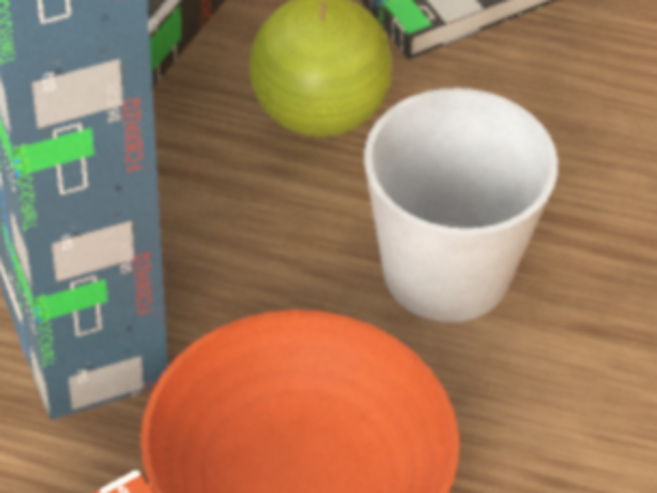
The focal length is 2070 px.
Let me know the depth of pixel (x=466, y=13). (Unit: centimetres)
106 cm.
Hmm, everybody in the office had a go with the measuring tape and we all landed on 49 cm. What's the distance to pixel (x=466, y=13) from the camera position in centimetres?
49 cm.
